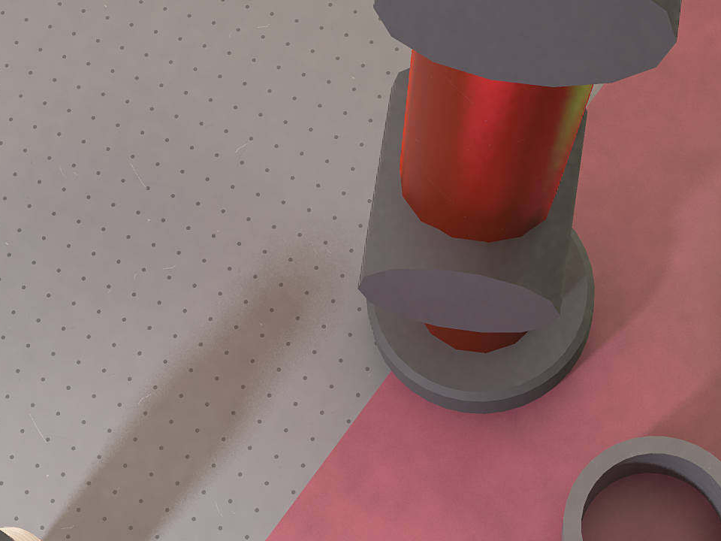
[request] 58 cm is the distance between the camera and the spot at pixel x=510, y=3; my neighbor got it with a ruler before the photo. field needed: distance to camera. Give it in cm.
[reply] 58 cm
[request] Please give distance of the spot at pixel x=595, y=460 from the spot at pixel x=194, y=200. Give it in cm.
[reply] 27.6 cm
